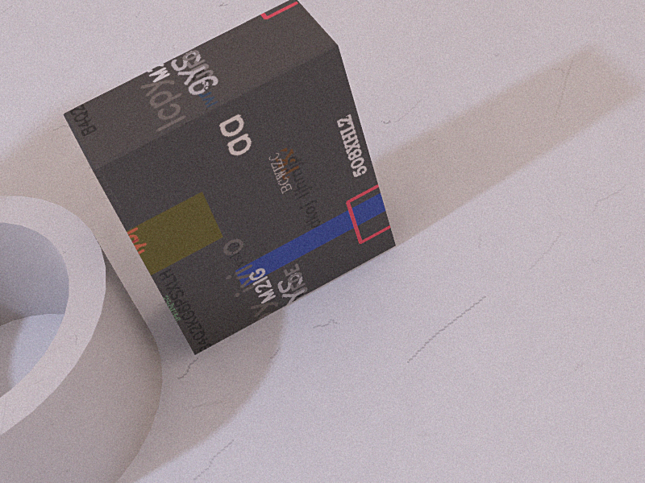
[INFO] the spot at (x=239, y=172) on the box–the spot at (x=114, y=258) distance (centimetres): 10
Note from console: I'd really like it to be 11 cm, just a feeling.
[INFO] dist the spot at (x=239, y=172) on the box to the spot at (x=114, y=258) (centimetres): 10
